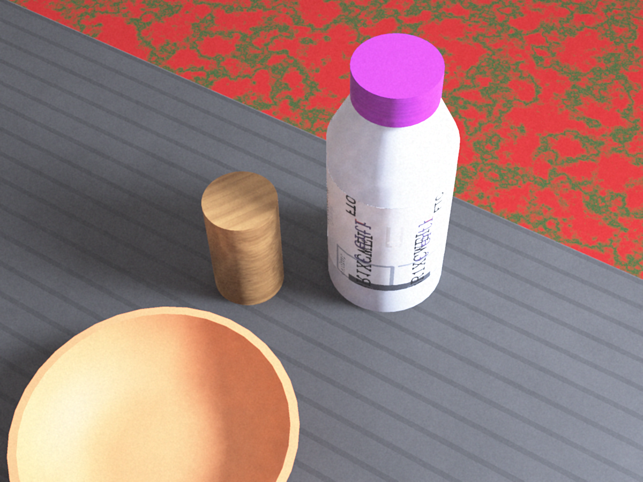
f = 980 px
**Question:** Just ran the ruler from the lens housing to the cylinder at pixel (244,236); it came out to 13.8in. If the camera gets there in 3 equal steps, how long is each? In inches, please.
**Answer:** 4.6

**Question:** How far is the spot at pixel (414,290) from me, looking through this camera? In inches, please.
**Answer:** 14.8

